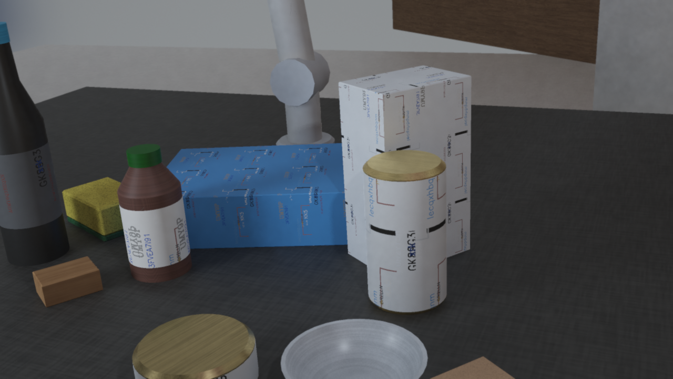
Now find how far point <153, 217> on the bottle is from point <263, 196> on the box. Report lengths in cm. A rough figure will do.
11 centimeters.
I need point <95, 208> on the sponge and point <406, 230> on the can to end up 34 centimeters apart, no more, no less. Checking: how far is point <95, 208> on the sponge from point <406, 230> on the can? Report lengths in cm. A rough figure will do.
36 centimeters.
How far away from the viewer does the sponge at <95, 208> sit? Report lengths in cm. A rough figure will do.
77 centimeters.
